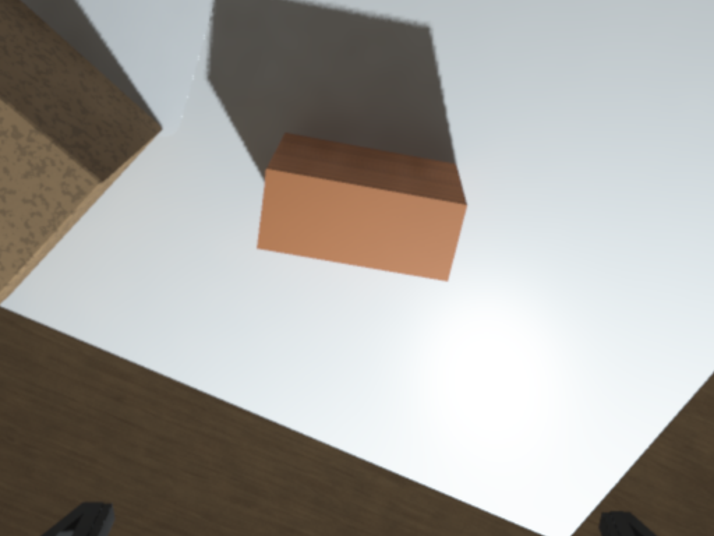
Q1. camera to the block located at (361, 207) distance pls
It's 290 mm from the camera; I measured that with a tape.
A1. 290 mm.

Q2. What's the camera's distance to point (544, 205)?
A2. 344 mm.

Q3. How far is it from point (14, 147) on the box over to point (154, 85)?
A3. 83 mm.

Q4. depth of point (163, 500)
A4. 1629 mm.

